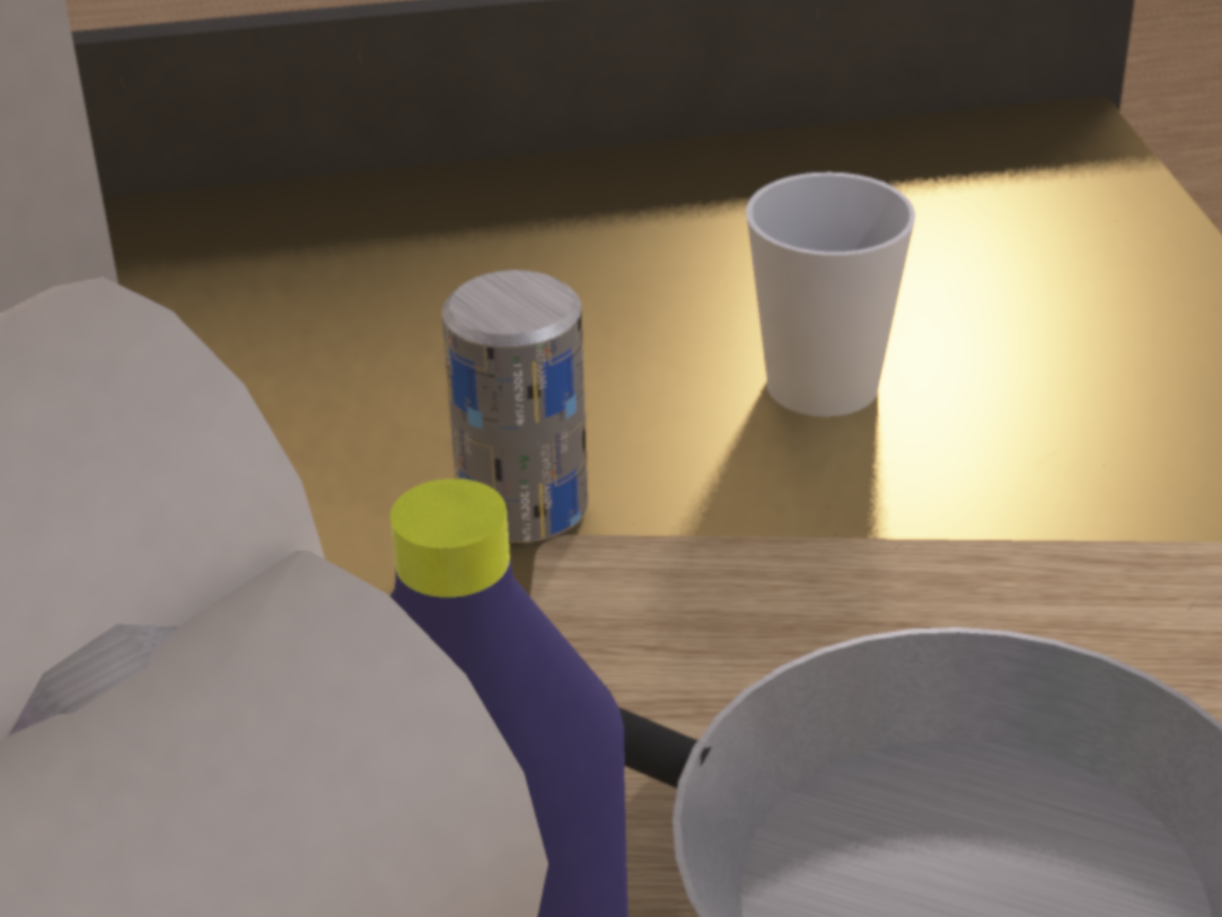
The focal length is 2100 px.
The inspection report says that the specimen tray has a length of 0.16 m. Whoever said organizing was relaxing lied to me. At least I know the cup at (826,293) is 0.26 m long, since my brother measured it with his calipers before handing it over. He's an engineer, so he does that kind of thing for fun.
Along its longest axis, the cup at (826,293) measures 0.26 m.
